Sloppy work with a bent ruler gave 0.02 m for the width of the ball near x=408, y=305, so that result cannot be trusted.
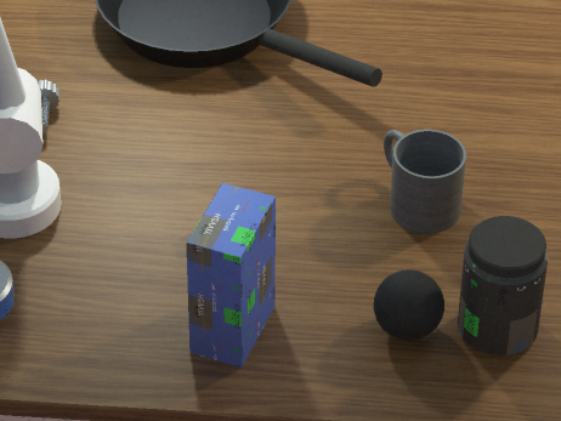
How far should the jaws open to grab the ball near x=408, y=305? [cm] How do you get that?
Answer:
Depth: about 209.2 cm
Edges: (374, 305), (443, 305)
Size in the image = 443 - 374 = 69 px
Focal length: about 2060 px
Physical size = depth * size in the image / focal length = 209.2 * 69 / 2060 = 7.0 cm
